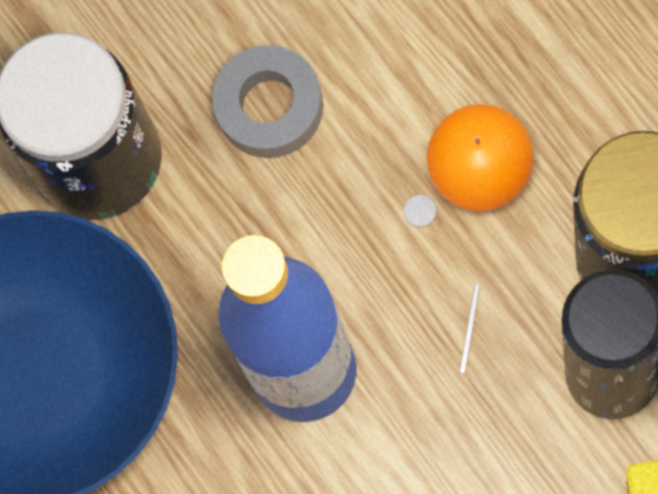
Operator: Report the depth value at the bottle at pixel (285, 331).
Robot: Approx. 4.5 ft.
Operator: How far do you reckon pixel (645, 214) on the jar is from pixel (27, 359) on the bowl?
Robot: Approx. 1.2 ft.
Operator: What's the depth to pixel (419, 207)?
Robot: Approx. 5.1 ft.
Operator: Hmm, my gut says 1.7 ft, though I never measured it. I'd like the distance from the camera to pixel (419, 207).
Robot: Approx. 5.1 ft.
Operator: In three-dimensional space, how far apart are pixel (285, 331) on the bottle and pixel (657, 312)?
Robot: Approx. 0.6 ft.
